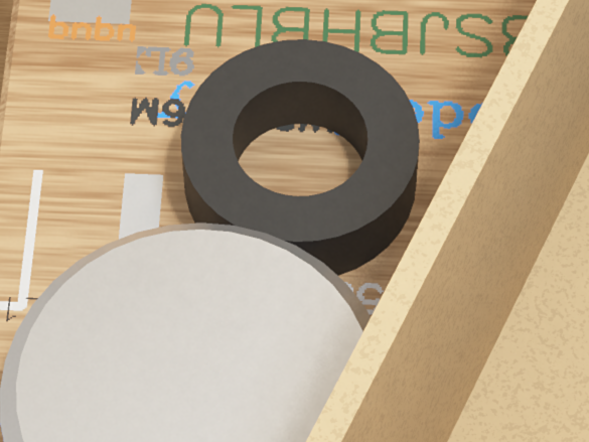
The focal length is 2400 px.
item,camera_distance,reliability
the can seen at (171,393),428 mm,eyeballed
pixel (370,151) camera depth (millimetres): 565
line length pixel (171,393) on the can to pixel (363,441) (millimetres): 87
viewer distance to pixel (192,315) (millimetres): 525
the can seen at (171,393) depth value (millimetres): 515
